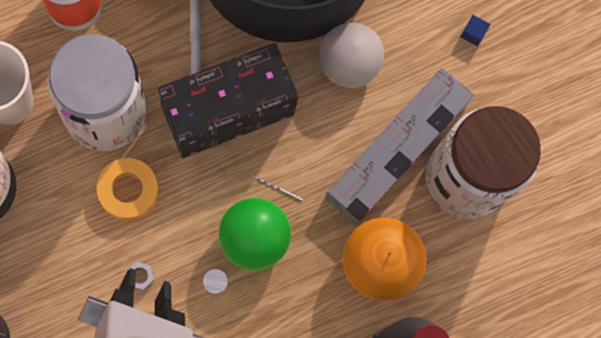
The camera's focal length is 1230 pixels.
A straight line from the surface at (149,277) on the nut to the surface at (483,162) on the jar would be 352 millimeters long.
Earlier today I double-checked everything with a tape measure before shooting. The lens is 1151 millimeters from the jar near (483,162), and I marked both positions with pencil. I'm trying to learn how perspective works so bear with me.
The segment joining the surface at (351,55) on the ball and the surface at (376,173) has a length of 122 millimeters.
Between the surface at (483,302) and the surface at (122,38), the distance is 466 millimeters.
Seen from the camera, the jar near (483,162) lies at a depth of 1151 millimeters.
